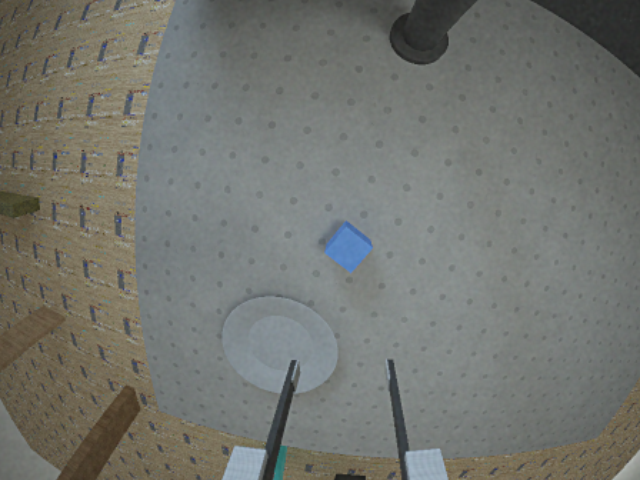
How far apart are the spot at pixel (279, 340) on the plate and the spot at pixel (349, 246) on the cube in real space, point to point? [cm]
Somewhere around 23.3 cm.
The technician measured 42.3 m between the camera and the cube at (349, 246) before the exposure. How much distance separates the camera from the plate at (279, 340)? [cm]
The plate at (279, 340) sits about 52.4 cm away.
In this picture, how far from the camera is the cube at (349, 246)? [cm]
42.3 m can't be right. It looks like about 42.3 cm.
